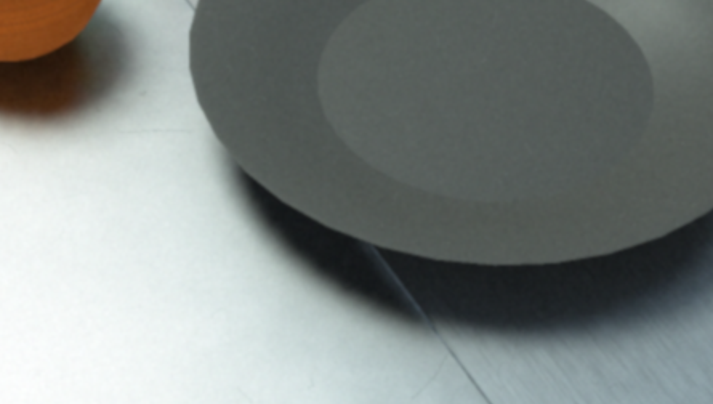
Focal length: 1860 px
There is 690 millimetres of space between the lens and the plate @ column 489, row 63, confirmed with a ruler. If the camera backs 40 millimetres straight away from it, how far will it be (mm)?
730 millimetres

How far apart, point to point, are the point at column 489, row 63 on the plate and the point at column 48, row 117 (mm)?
163 millimetres

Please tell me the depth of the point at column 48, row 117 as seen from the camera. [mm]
676 millimetres

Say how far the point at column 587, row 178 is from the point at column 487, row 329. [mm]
75 millimetres

